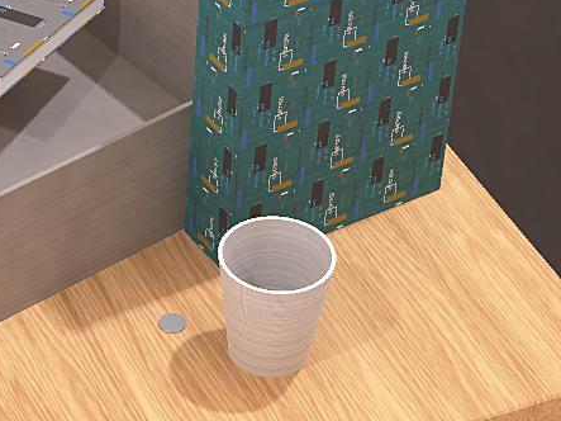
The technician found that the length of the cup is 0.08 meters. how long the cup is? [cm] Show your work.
Actual size ≈ 8.0 cm (from the question)
No estimate is needed, so the answer is 8.0 cm.
